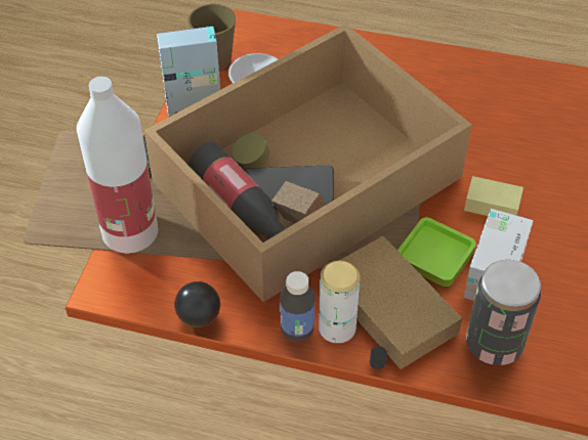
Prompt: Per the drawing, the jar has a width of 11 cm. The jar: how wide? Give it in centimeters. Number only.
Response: 11

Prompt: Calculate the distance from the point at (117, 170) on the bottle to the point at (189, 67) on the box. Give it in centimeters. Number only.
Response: 39

